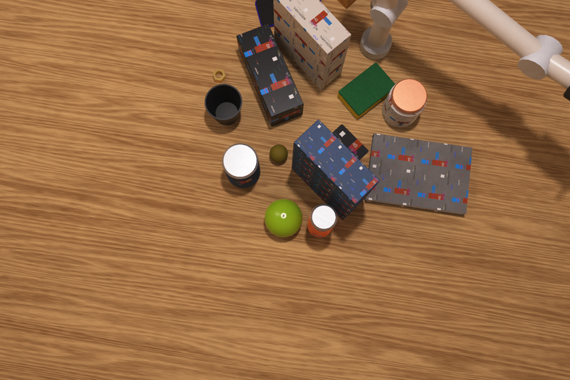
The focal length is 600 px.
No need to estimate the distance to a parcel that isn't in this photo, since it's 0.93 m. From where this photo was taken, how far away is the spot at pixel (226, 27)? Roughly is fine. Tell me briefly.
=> Roughly 1.36 m from the viewpoint.
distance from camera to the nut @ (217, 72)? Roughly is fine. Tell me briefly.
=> 1.34 m, roughly.
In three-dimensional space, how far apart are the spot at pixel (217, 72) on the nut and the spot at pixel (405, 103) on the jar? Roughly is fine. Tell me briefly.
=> 0.42 m
